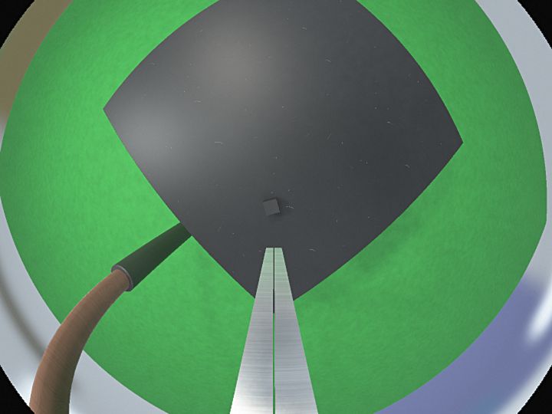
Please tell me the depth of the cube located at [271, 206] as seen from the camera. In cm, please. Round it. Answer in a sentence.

The camera is 37 cm from the cube located at [271, 206].

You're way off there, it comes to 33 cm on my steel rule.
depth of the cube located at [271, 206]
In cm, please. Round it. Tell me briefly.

33 cm, going by the figure you gave.

